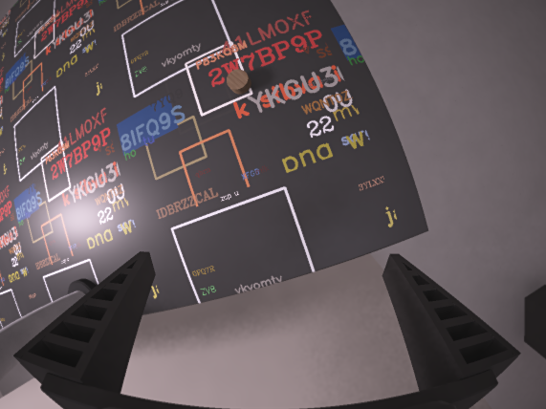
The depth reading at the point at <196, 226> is 39.4 centimetres.
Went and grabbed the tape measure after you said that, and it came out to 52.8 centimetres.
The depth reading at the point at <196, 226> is 52.8 centimetres.
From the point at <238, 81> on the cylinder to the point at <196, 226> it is 28.1 centimetres.
